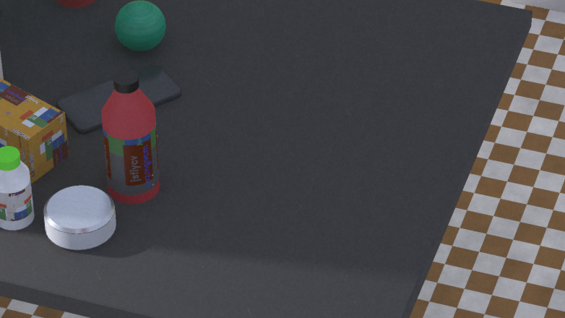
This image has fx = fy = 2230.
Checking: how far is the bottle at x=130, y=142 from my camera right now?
~8.7 ft.

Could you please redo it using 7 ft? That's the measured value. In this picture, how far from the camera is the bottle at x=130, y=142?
7 ft.

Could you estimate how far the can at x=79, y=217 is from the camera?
~7 ft.

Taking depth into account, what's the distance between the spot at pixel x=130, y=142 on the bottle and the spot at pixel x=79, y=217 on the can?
~0.3 ft.

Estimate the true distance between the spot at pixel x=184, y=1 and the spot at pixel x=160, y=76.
~0.5 ft.

